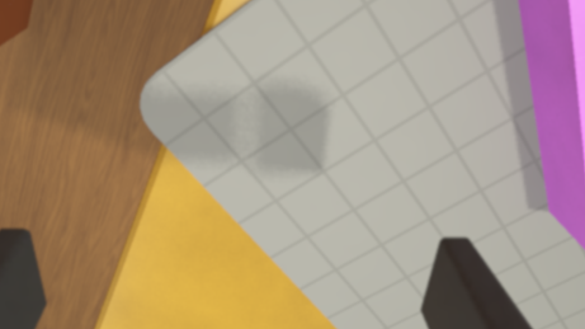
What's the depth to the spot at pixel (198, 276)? 18.7 cm.
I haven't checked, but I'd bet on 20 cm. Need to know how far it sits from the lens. 18.7 cm.
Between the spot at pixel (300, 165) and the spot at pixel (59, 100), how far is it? 77.8 cm.
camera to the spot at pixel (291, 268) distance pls 18.6 cm.
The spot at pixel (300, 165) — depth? 16.4 cm.
